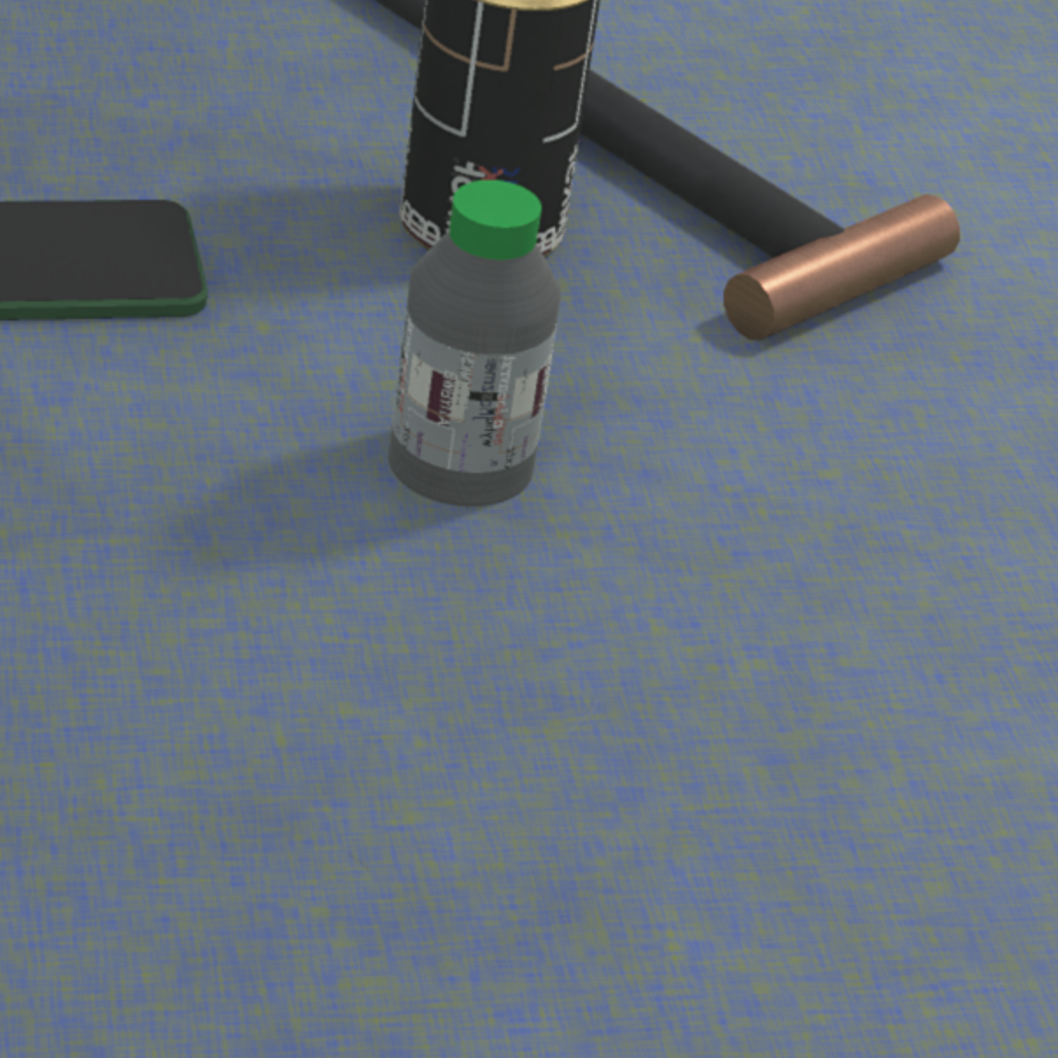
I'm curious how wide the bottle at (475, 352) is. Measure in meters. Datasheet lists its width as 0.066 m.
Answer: 0.066
